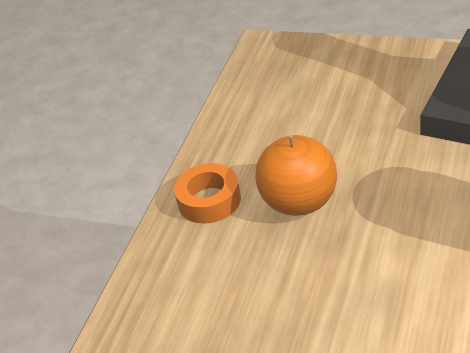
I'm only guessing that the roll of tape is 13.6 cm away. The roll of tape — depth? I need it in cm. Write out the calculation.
Real size: about 5.3 cm
Edges: (176, 199), (238, 187)
Size in the image = sqrt((238 - 176)^2 + (199 - 187)^2) = 63 px
Focal length: about 830 px
Depth = focal length * real size / size in the image = 830 * 5.3 / 63 = 69.8 cm
